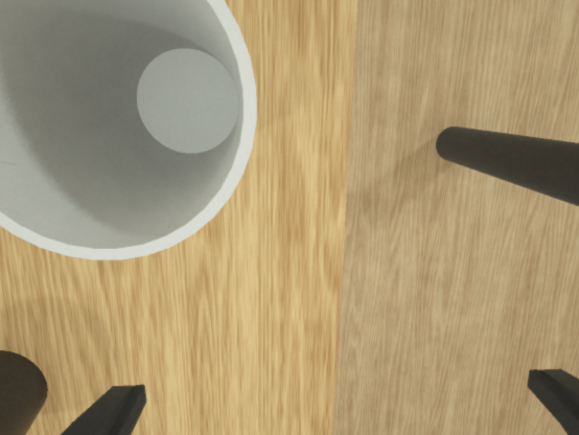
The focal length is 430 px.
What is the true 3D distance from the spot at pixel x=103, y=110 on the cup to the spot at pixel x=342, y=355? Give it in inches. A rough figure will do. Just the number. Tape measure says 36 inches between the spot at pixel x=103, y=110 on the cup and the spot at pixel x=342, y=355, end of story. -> 36
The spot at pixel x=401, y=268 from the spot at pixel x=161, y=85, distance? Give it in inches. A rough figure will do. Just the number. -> 32
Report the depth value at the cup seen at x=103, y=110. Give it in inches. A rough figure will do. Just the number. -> 5
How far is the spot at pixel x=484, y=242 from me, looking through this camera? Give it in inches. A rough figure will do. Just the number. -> 35
